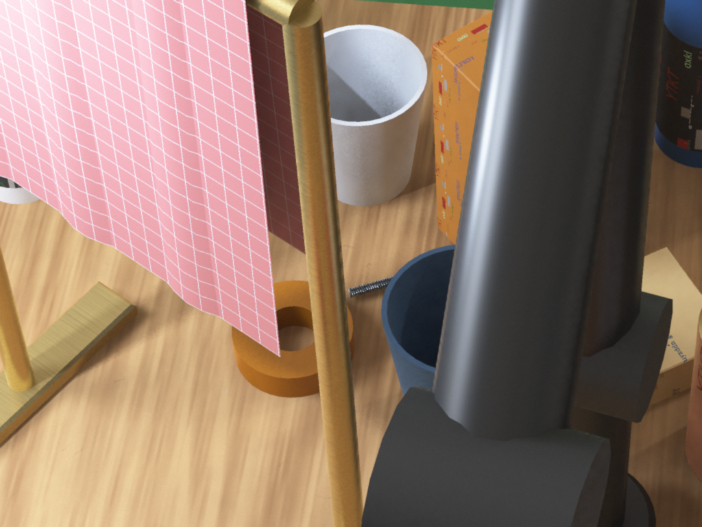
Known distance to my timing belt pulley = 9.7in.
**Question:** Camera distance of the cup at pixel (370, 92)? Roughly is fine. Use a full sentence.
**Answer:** The camera sees the cup at pixel (370, 92) at a depth of 58in.

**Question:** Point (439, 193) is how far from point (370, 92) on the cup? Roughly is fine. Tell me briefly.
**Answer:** Straight-line distance, point (370, 92) on the cup to point (439, 193): 3in.

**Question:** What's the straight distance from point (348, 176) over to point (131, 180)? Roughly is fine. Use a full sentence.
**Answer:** The direct distance between point (348, 176) and point (131, 180) works out to 14in.

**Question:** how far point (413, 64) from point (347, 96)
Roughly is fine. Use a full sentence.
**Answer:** Taking depth into account, point (413, 64) and point (347, 96) are 2in apart.

